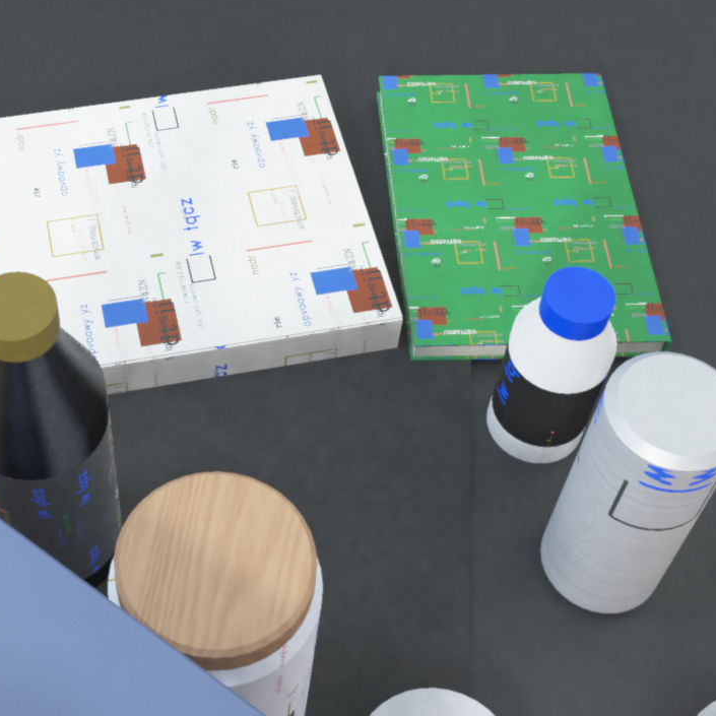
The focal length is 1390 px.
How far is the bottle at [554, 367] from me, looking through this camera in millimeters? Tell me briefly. Close to 599 millimetres.
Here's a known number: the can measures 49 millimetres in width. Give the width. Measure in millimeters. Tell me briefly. No need to estimate: it's 49 millimetres.
